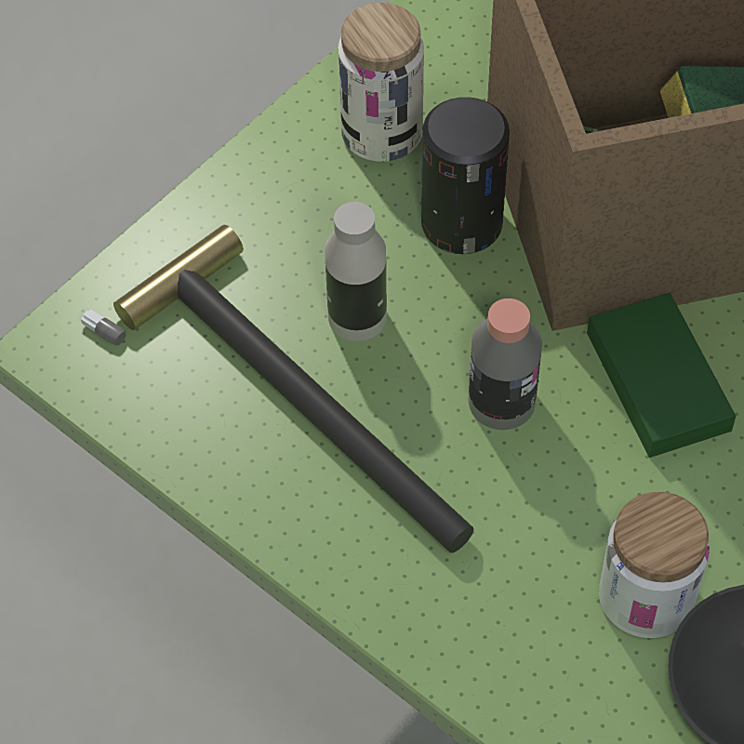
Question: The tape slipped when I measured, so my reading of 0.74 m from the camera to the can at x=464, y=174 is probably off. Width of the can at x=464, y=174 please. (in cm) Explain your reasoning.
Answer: Depth ≈ 150.9 cm
Opposite edges: (422, 174), (505, 176)
Size in pixels = √((505 - 422)² + (176 - 174)²) = 83 px
Focal length ≈ 1970 px
Actual size = depth · size in pixels / focal length = 150.9 · 83 / 1970 = 6.4 cm
